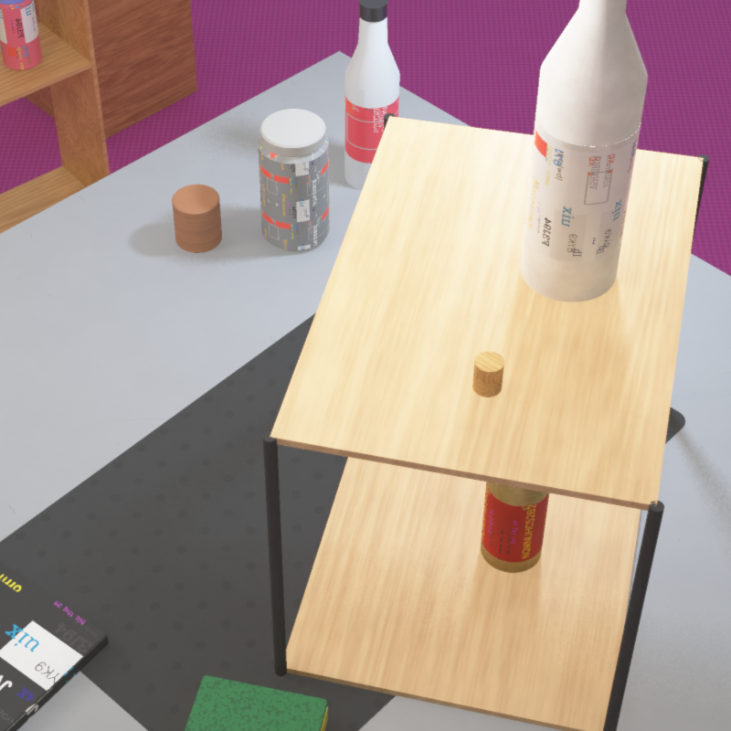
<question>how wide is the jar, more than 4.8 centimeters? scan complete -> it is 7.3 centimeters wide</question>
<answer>Yes</answer>
